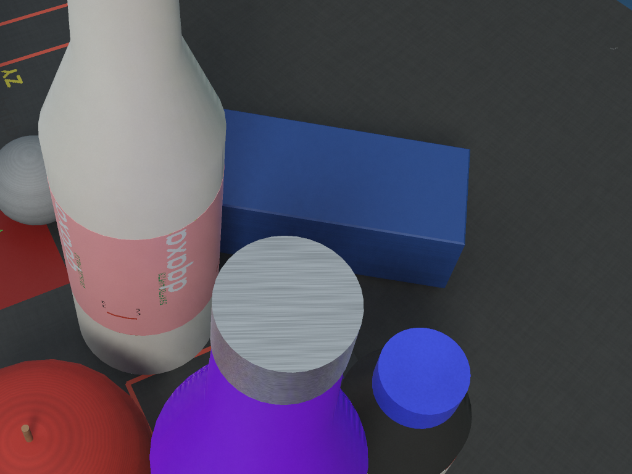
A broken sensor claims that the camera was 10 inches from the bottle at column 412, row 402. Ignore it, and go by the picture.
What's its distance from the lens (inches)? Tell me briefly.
12.7 inches, roughly.
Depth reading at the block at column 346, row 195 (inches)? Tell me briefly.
Estimated at 17.4 inches.
